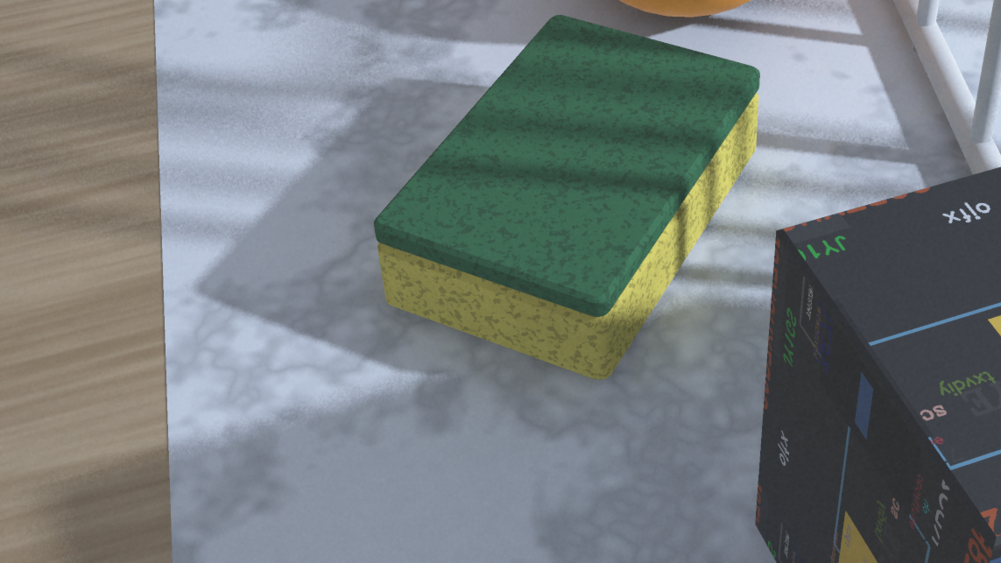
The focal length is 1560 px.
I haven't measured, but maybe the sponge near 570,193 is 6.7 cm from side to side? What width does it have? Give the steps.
Distance: about 35.7 cm
Edge pixels: (464, 116), (685, 258)
Apparent size = sqrt((685 - 464)^2 + (258 - 116)^2) = 263 px
Physical size = distance * apparent size / focal length = 35.7 * 263 / 1560 = 6.0 cm
